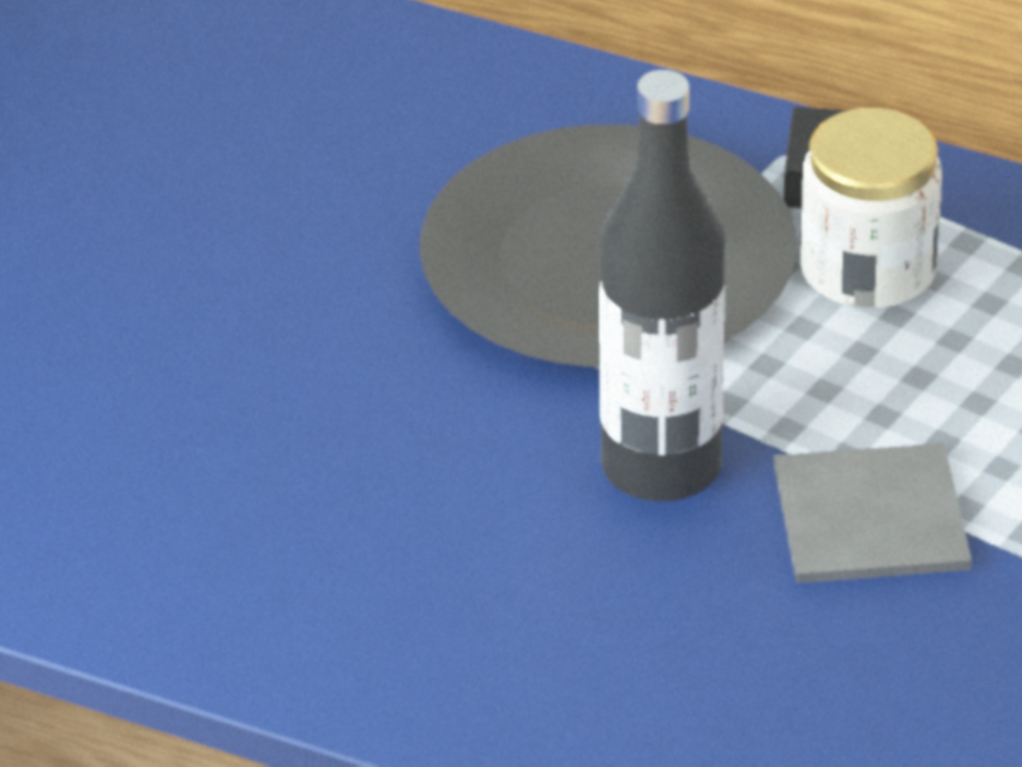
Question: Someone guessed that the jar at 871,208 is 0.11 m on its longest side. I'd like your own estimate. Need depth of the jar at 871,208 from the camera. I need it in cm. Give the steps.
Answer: Physical size ≈ 12.9 cm
Endpoints: (869, 308), (874, 109)
Size in pixels = √((874 - 869)² + (308 - 109)²) = 199 px
Focal length ≈ 5340 px
Distance = focal length × physical size / size in pixels = 5340 × 12.9 / 199 = 346.2 cm
